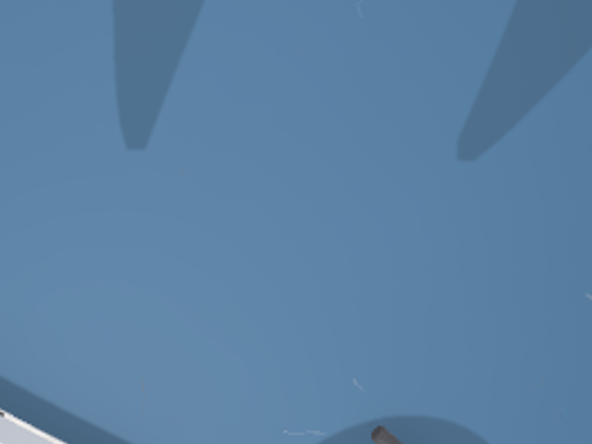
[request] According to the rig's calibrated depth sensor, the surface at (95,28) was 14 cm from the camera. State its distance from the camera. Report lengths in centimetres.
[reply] 14
